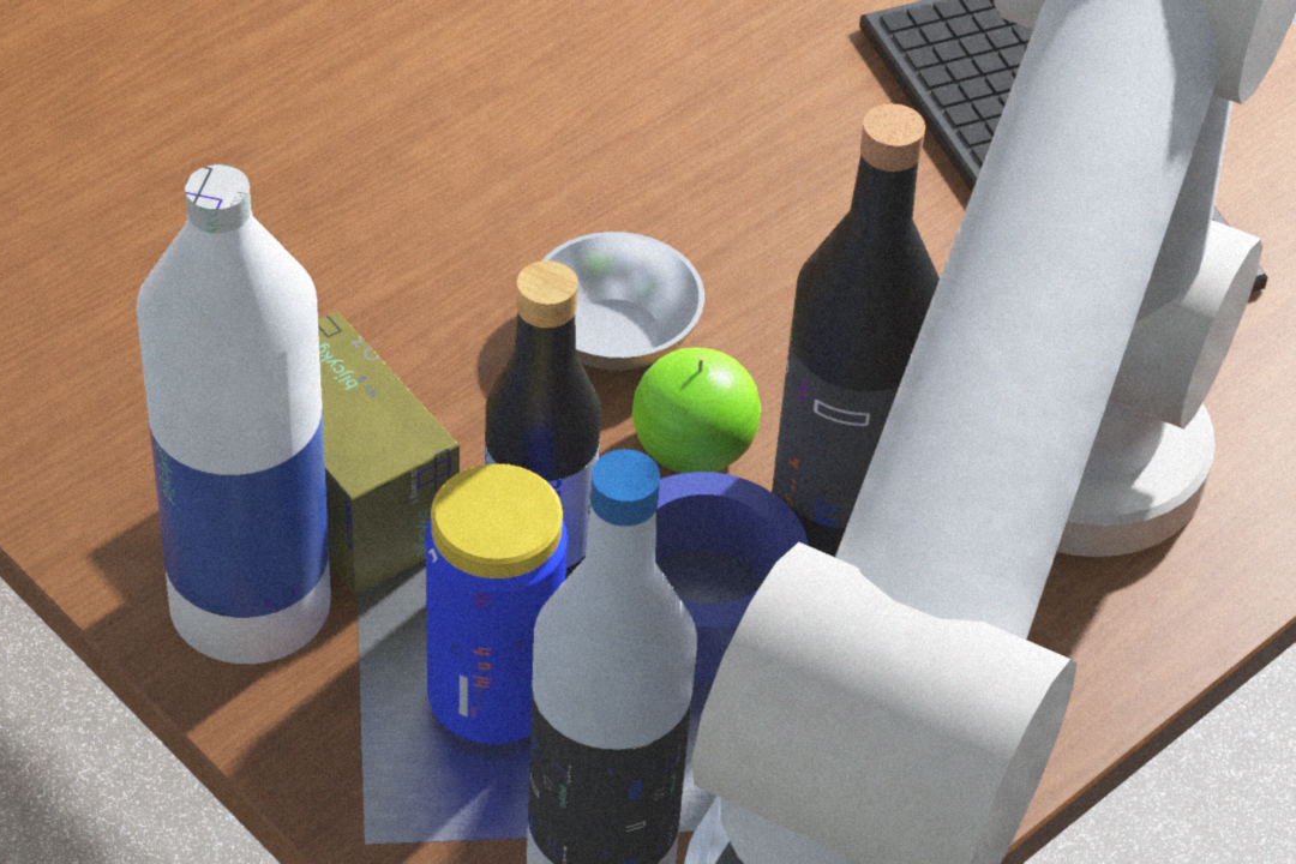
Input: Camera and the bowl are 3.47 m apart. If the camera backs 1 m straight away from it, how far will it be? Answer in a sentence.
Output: That would be 4.47 m.
